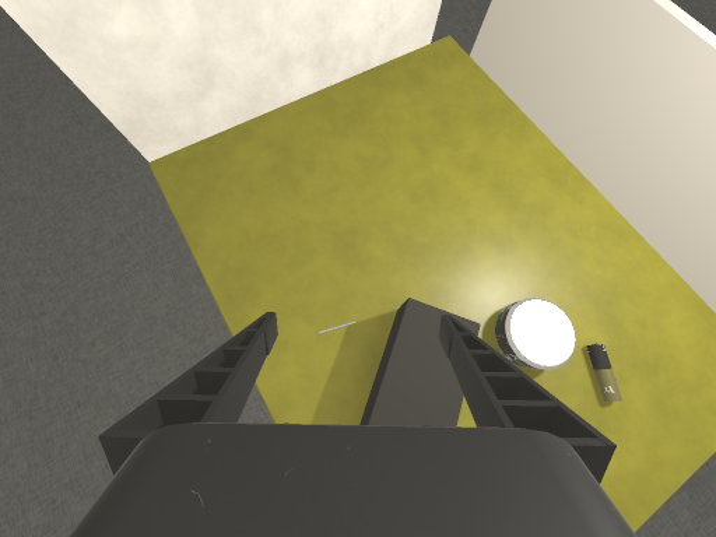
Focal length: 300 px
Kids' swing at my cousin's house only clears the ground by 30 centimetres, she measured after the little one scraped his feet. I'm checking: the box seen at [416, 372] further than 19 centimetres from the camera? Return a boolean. true
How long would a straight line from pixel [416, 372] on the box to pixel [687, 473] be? 35.2 centimetres
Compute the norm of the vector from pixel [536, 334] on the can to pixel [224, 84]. 56.1 centimetres
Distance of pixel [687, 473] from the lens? 34.6 centimetres
